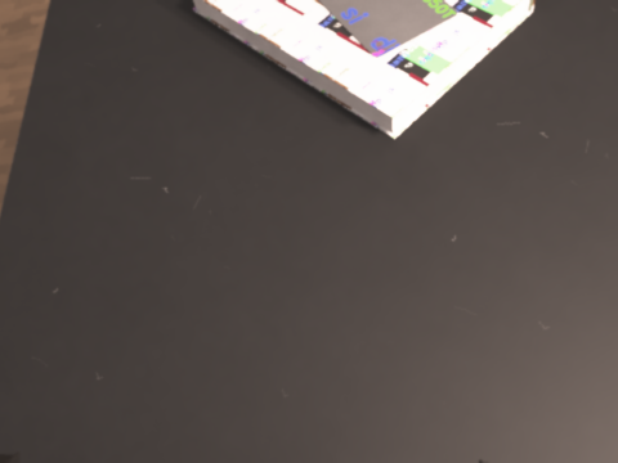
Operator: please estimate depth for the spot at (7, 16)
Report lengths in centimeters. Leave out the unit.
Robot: 164.6
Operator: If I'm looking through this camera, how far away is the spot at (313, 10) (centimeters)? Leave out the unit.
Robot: 35.5
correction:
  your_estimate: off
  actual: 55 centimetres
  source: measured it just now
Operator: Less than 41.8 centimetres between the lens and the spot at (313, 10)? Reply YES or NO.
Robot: NO.
